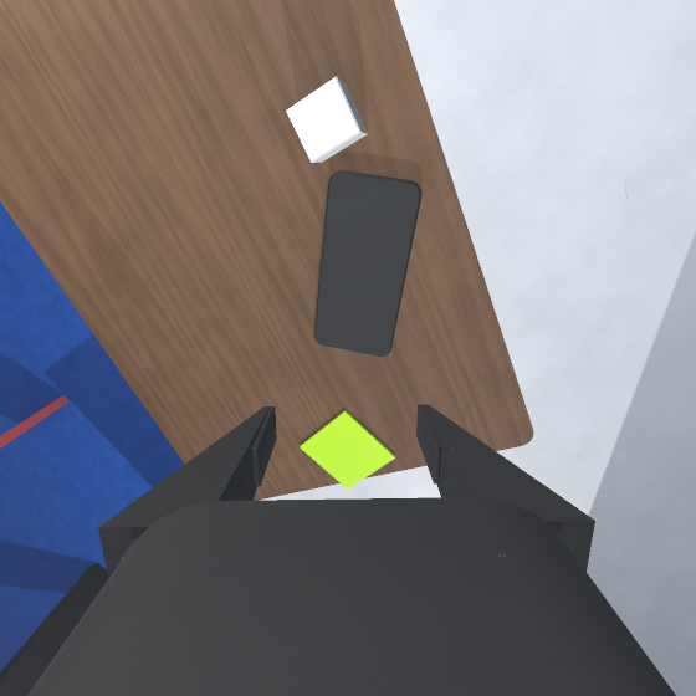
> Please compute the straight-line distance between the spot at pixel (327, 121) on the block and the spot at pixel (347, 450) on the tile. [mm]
319
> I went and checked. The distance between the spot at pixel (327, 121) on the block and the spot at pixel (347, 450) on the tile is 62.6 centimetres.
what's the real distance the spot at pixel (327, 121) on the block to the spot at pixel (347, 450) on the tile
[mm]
626
